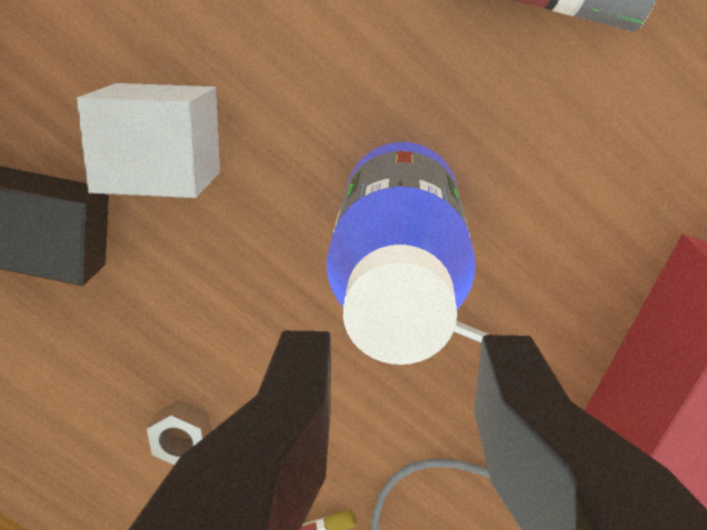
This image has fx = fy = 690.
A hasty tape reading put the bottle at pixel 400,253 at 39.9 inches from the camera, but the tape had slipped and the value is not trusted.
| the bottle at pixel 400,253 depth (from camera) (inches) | 7.2 |
